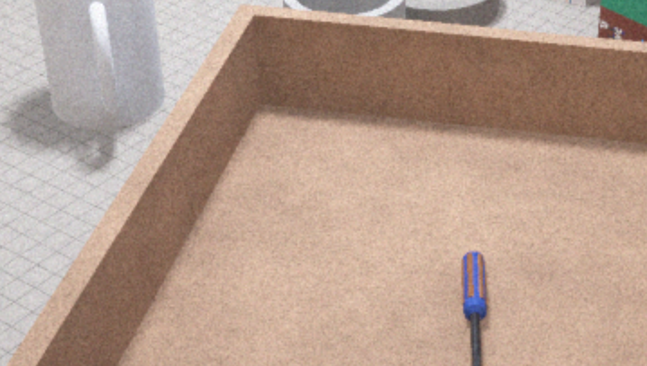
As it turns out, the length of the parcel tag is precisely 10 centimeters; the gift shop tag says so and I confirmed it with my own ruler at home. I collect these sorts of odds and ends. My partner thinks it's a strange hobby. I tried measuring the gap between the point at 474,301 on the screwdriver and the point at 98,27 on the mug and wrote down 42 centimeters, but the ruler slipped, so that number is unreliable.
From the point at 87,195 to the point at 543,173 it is 29.7 centimeters.
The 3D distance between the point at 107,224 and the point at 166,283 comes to 8.3 centimeters.
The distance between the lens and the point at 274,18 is 91.6 centimeters.
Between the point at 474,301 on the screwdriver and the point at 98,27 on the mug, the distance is 30.8 centimeters.
